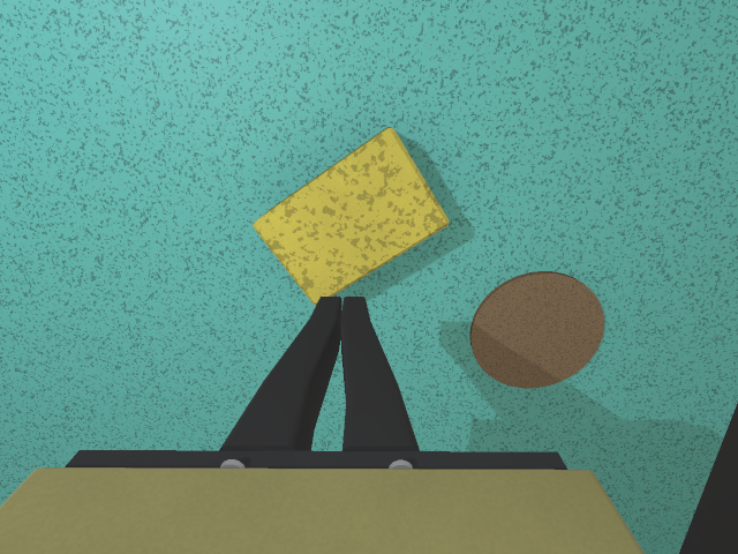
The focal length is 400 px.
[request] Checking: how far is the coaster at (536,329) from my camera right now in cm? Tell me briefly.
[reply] The depth at the coaster at (536,329) is 27.3 cm.
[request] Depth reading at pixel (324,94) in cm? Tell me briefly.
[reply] The camera sees pixel (324,94) at a depth of 22.6 cm.
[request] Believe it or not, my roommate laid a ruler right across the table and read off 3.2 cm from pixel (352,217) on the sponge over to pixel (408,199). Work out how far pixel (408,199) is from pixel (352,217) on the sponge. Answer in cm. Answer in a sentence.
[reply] The straight-line distance between pixel (352,217) on the sponge and pixel (408,199) is 3.2 cm.
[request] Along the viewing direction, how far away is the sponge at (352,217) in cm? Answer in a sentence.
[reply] The z-distance from the camera to the sponge at (352,217) is 21.9 cm.
